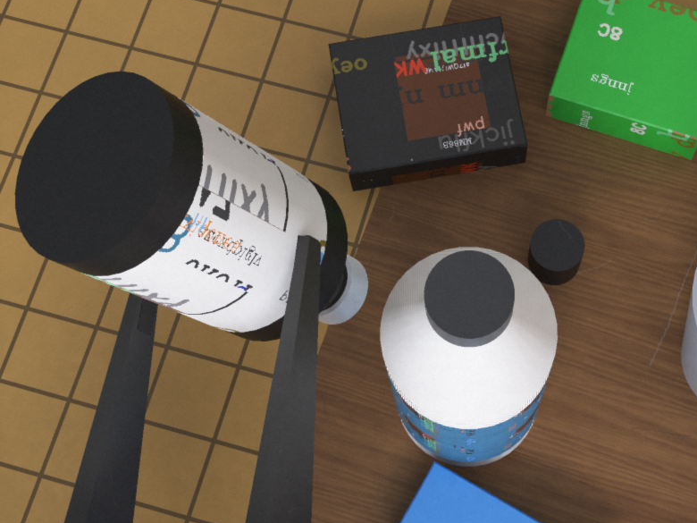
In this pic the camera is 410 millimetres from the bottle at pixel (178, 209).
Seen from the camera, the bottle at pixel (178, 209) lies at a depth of 410 millimetres.
